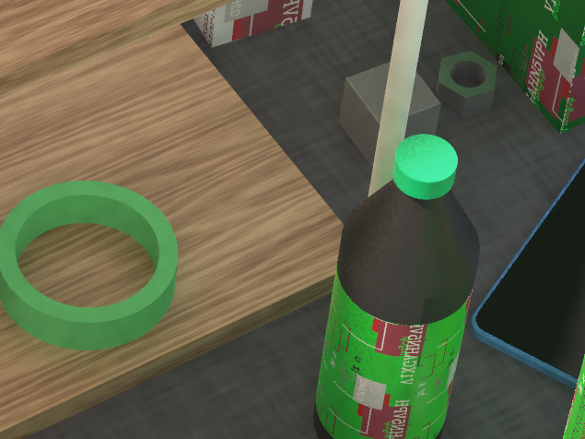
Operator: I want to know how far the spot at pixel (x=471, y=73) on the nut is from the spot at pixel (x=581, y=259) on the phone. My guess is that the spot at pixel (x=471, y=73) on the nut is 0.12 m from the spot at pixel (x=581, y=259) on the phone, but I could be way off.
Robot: roughly 0.15 m
